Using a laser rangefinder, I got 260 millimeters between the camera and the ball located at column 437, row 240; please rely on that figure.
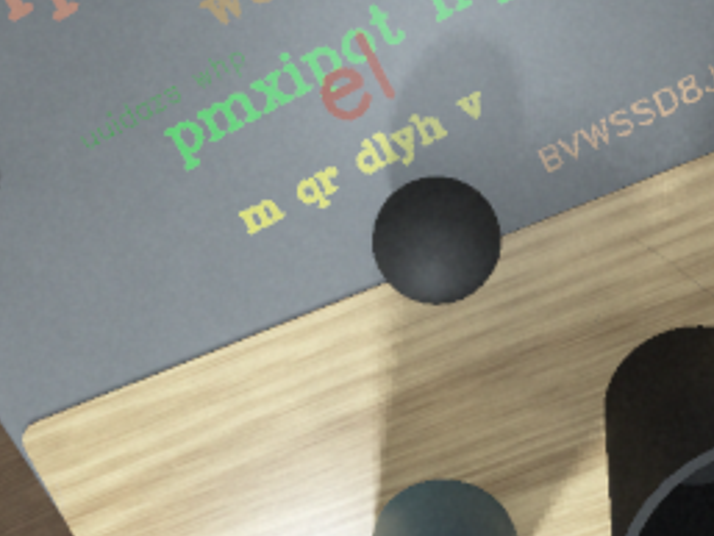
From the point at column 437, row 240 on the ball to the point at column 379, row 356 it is 59 millimeters.
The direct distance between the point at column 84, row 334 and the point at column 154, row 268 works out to 31 millimeters.
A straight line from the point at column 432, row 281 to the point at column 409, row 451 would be 73 millimeters long.
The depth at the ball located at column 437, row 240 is 260 millimeters.
